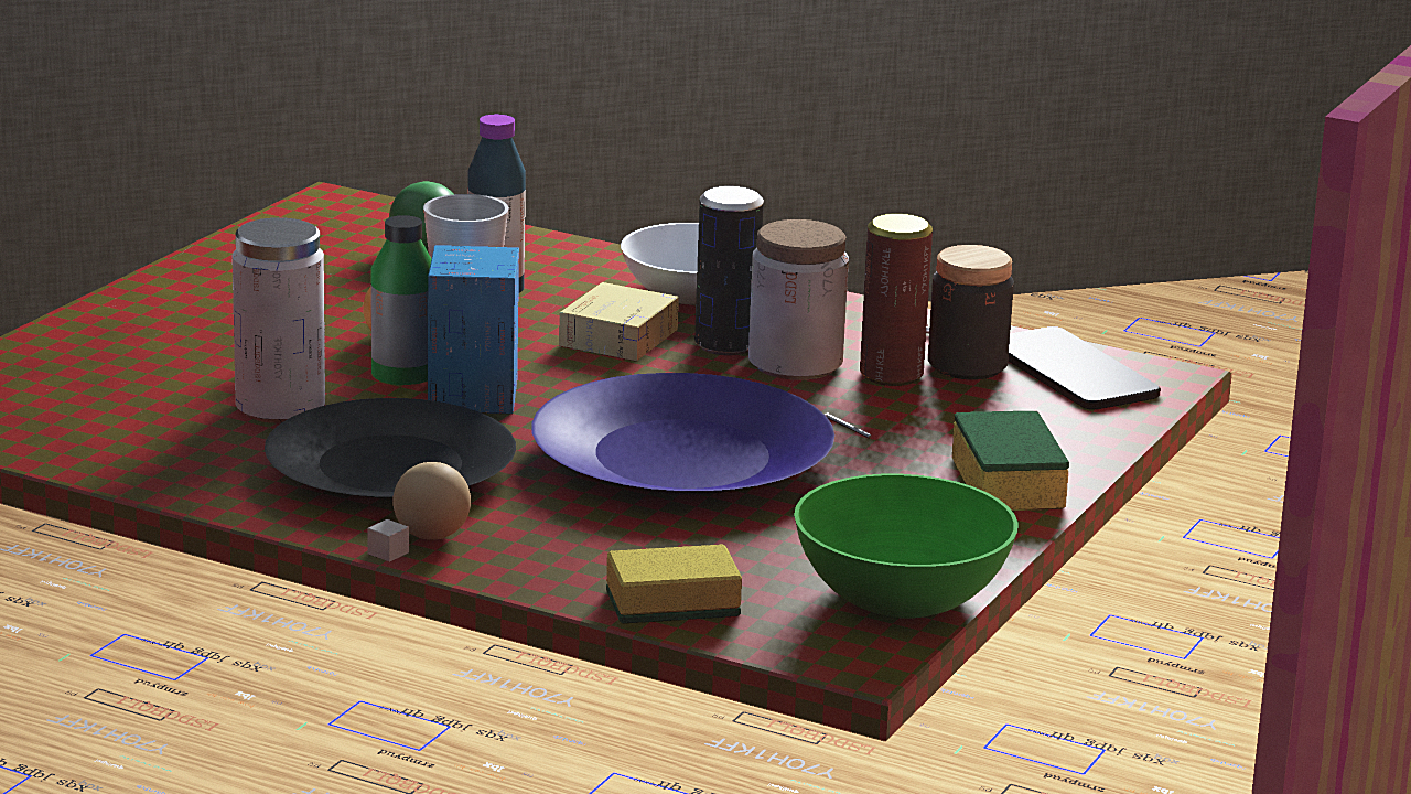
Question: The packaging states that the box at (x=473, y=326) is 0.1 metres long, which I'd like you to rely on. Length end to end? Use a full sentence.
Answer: The true length of the box at (x=473, y=326), not its pixel size, is 0.1 metres.

